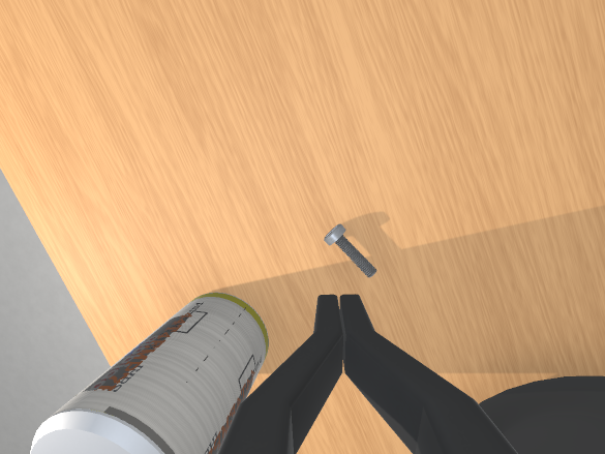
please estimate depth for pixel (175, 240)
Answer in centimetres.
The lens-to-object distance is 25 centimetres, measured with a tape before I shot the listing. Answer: 25 centimetres
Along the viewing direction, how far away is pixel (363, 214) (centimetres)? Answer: 21 centimetres
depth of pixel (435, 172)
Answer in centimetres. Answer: 19.2 centimetres
